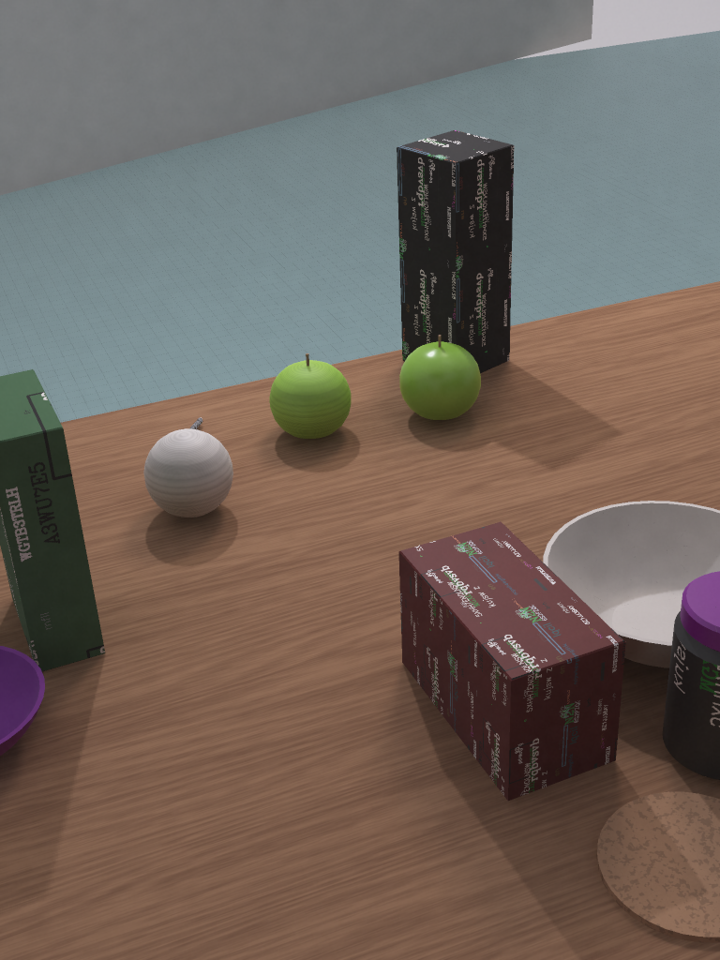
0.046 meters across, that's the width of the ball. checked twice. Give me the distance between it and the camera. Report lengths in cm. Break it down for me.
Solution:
True size ≈ 4.6 cm (given)
Edges: (143, 473), (232, 473)
Apparent size = 232 − 143 = 89 px
Focal length ≈ 1240 px
Distance = focal length × true size ÷ apparent size = 1240 × 4.6 ÷ 89 = 64.1 cm
